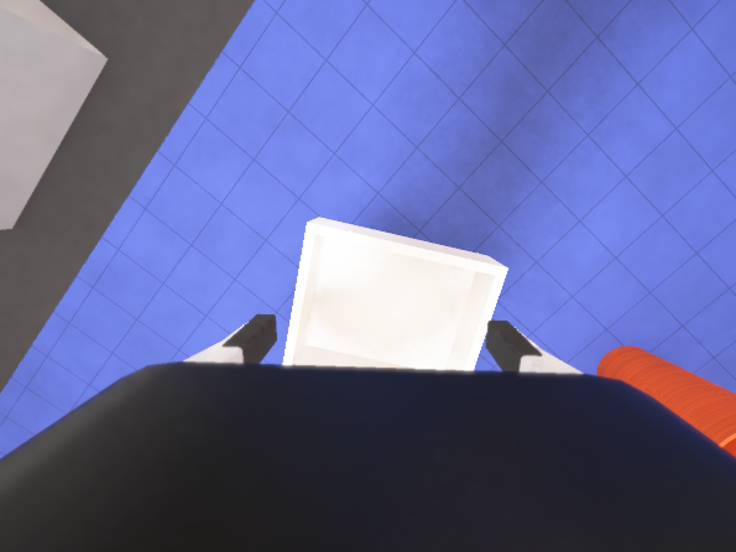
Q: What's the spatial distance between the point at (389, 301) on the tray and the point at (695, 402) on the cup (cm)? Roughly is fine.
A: 22 cm.
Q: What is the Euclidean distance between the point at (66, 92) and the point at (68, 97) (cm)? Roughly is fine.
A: 2 cm.
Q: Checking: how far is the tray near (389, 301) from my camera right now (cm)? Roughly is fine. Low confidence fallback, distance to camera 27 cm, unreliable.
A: 29 cm.
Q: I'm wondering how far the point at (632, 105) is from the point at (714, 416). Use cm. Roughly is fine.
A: 22 cm.
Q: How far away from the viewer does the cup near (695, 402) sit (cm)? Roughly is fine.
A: 21 cm.
